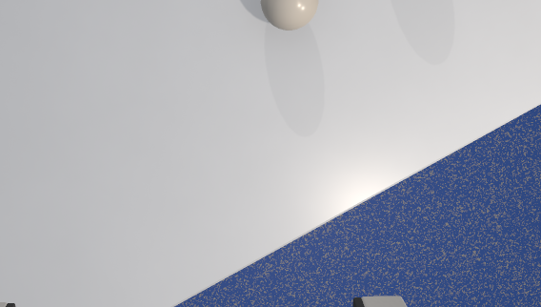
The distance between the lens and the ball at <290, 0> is 38.3 centimeters.
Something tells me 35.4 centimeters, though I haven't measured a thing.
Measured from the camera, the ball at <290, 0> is 38.3 centimeters away.
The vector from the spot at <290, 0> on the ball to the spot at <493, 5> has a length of 17.4 centimeters.
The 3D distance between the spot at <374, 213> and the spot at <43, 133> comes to 84.6 centimeters.
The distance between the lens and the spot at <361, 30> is 43.5 centimeters.
